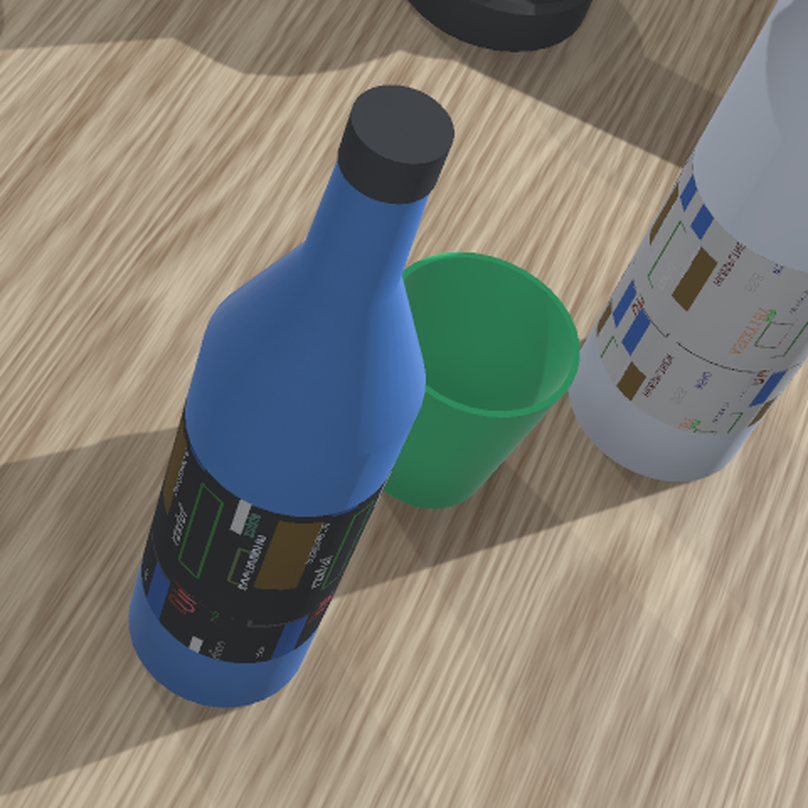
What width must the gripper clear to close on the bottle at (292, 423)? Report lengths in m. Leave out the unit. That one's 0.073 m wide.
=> 0.073
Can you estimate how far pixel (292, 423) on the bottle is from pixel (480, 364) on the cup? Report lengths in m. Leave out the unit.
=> 0.252
